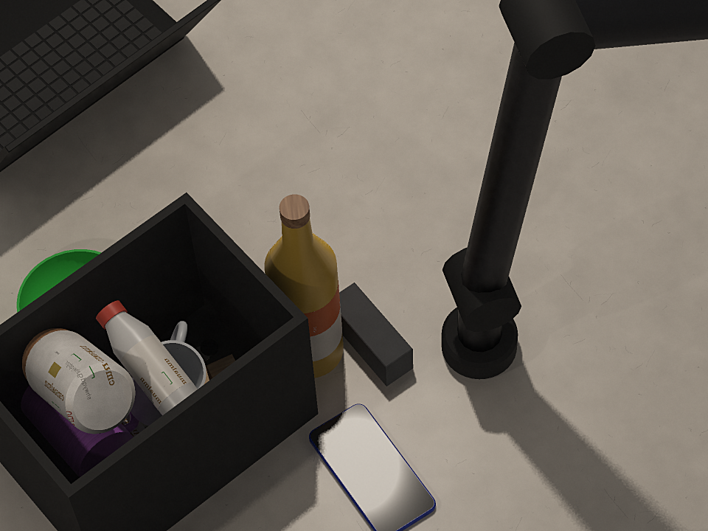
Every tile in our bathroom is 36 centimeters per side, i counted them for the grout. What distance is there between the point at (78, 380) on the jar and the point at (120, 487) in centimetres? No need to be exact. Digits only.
12
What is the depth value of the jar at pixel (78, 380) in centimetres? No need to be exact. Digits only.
202
